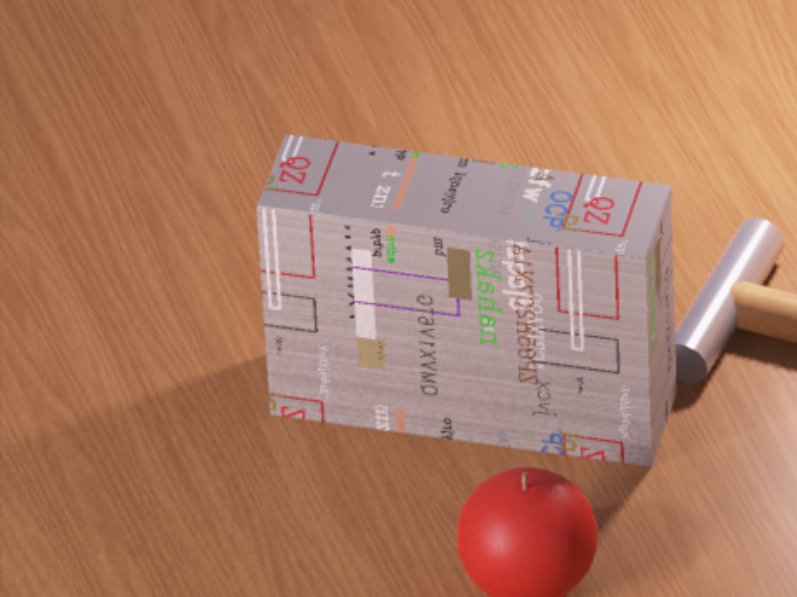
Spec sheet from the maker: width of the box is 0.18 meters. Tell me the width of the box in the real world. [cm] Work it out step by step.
Real span ≈ 18.0 cm (from the question)
No estimate is needed, so the answer is 18.0 cm.
